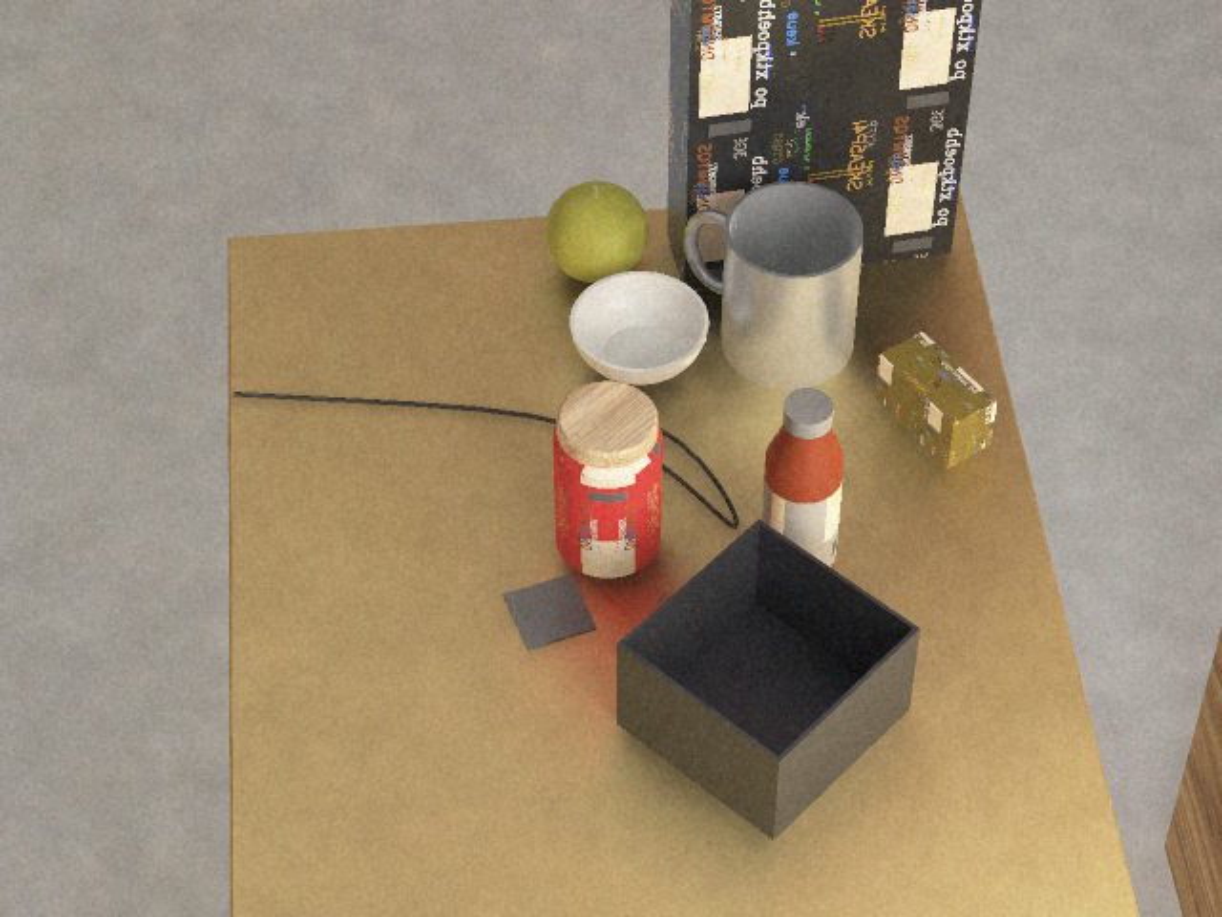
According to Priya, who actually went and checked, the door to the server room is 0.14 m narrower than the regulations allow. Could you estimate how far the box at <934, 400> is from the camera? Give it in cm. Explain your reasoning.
Physical size ≈ 9.1 cm
Opposite edges: (886, 352), (985, 448)
Size in the image = √((985 - 886)² + (448 - 352)²) = 138 px
Focal length ≈ 2830 px
Distance = focal length × physical size / size in the image = 2830 × 9.1 / 138 = 186.6 cm
